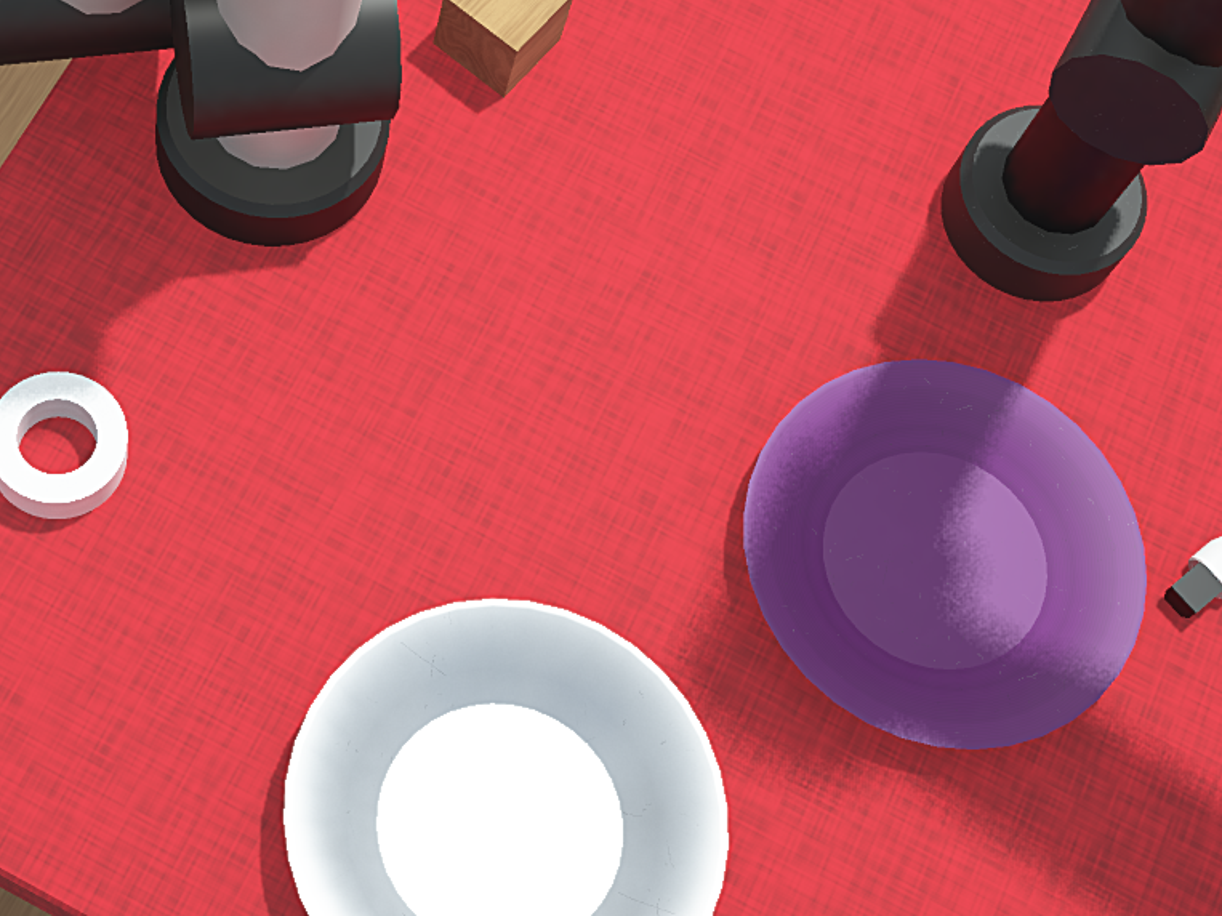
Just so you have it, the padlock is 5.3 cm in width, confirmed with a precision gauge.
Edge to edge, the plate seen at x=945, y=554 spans 16.2 cm.
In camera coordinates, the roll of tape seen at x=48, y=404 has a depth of 98.6 cm.
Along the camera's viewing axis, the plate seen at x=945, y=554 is 100 cm out.
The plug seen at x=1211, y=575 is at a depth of 99.5 cm.
